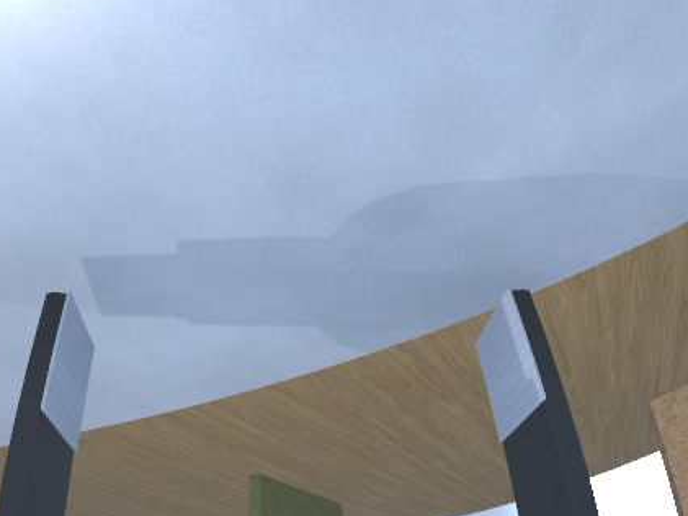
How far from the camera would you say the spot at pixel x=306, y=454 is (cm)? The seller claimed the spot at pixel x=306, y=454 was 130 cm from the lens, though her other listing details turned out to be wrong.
217cm
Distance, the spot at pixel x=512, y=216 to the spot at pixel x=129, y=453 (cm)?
233.4cm
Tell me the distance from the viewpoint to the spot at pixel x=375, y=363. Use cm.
156.2cm
